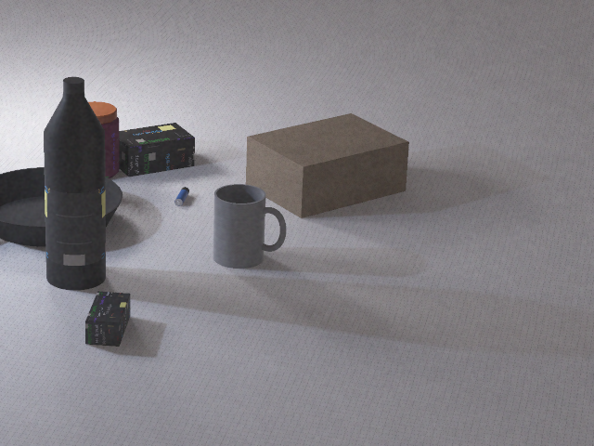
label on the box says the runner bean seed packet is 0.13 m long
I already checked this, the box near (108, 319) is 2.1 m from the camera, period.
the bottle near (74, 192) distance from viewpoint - 2.2 m
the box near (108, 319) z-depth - 2.1 m
